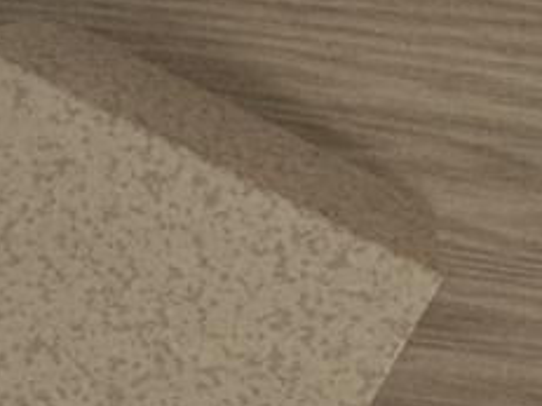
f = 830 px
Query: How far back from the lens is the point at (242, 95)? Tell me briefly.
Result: The z-distance from the camera to the point at (242, 95) is 0.22 m.
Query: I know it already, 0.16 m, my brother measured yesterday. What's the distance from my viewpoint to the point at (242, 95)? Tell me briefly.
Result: The point at (242, 95) sits 0.16 m from the camera.
